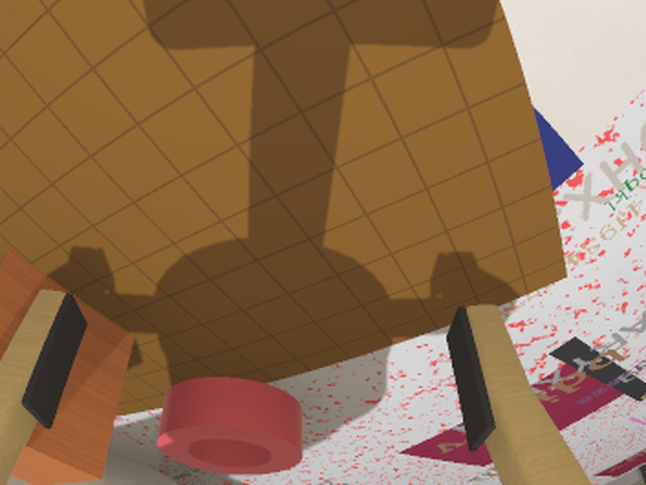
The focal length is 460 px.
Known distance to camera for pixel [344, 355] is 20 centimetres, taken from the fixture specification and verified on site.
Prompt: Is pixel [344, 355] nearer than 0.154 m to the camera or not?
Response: No

